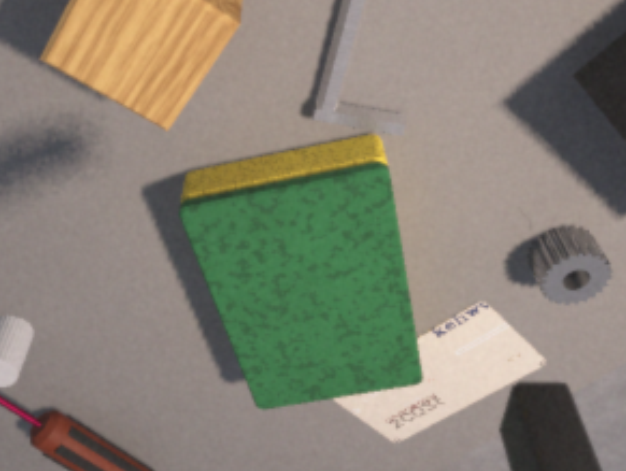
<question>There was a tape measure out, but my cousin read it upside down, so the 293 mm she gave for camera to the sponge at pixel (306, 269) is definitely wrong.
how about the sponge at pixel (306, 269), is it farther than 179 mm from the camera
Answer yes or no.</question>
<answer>yes</answer>
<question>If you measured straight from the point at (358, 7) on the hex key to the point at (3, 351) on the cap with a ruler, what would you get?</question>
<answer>about 187 mm</answer>
